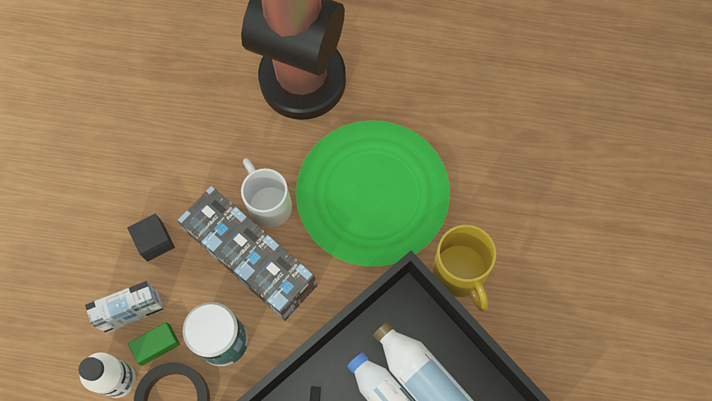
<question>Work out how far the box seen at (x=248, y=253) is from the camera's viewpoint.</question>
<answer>around 1222 millimeters</answer>
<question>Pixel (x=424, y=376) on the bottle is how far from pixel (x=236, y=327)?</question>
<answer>around 265 millimeters</answer>
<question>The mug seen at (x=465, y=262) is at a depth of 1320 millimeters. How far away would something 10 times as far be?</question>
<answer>13200 millimeters</answer>
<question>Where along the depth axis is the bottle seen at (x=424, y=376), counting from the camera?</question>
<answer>around 1207 millimeters</answer>
